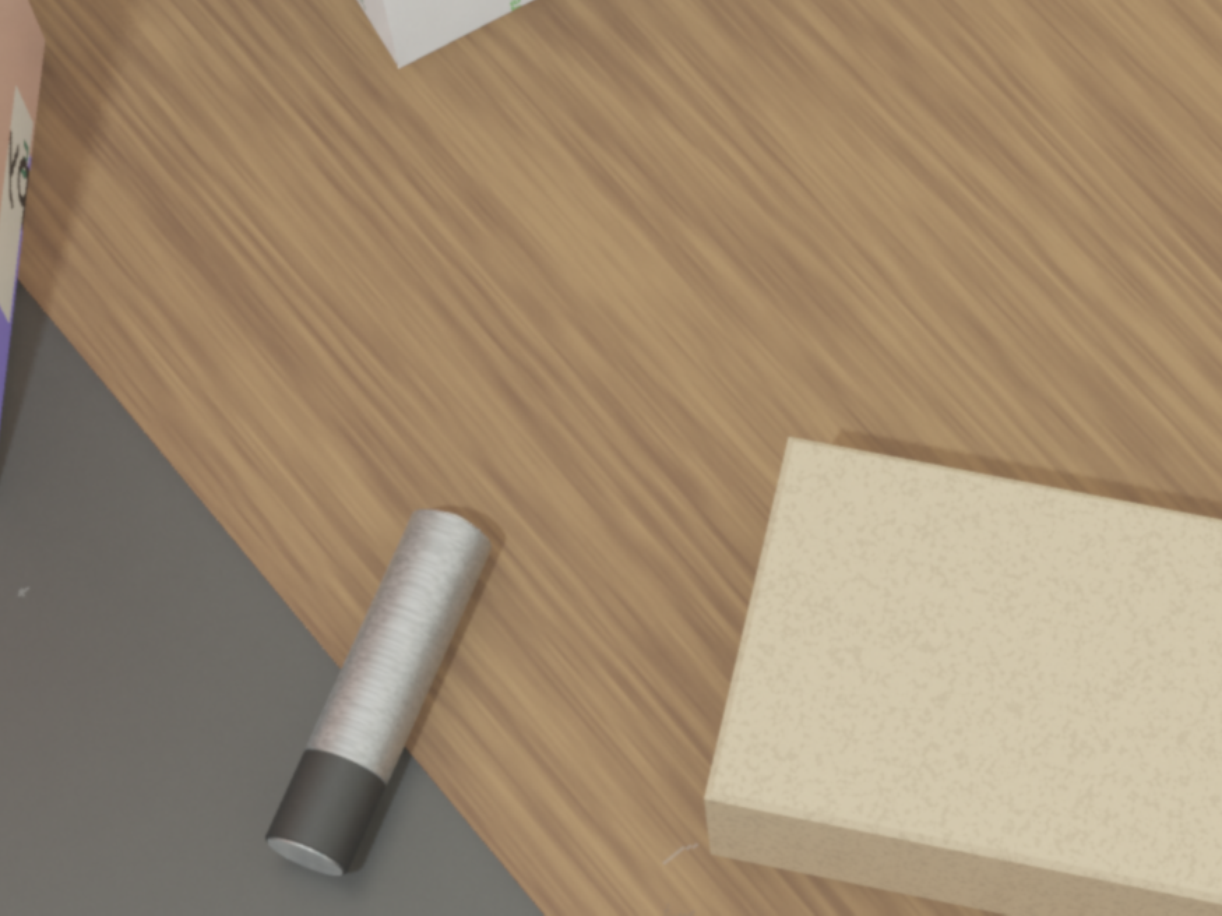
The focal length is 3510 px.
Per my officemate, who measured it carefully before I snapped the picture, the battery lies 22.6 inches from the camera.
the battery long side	2.5 inches.
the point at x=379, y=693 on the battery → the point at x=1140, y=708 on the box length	4.9 inches.
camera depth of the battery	22.6 inches.
